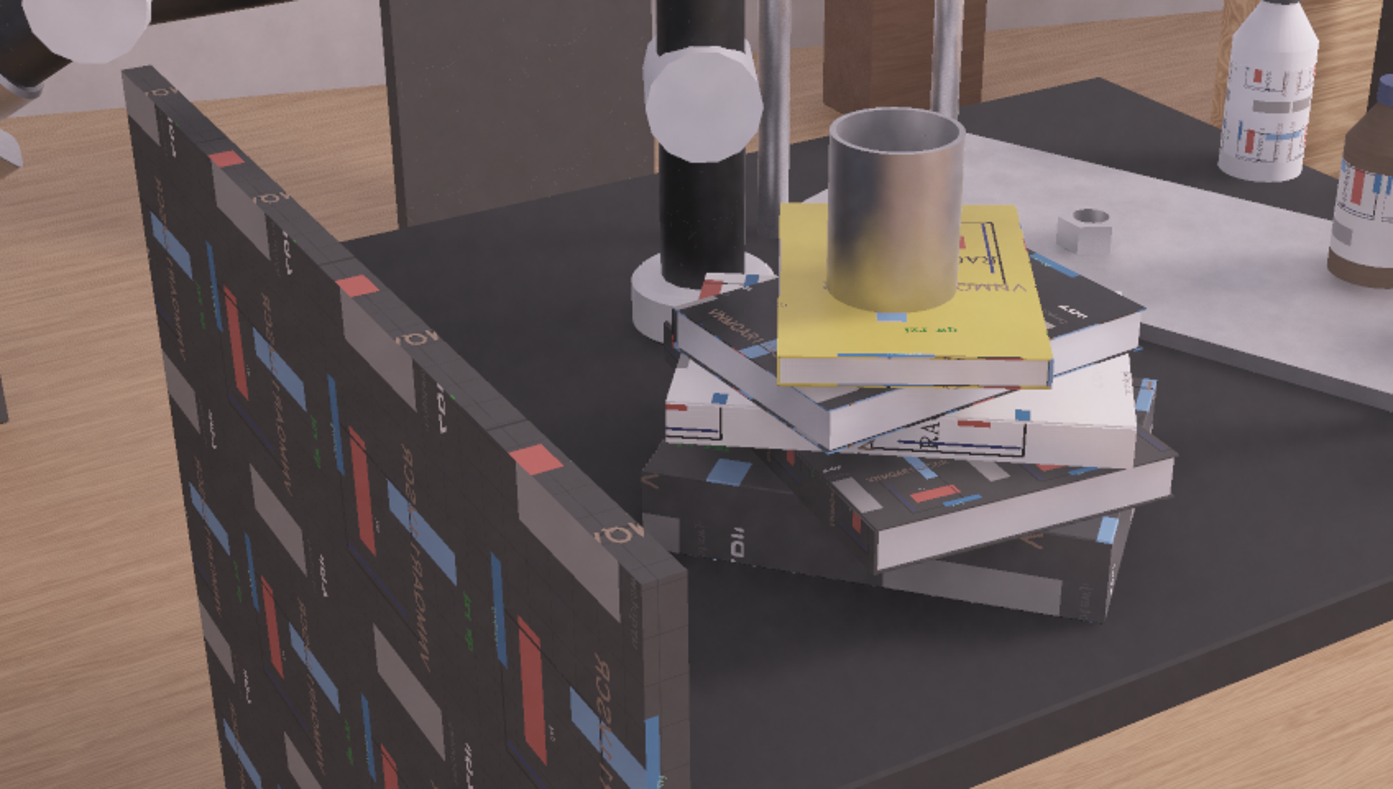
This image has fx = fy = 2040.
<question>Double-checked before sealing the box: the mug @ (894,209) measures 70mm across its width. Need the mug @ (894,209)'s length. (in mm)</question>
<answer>116mm.</answer>
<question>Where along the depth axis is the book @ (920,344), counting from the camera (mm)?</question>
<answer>1068mm.</answer>
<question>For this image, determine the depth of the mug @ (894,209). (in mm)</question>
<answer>1074mm.</answer>
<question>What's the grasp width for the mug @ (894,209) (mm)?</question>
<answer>70mm.</answer>
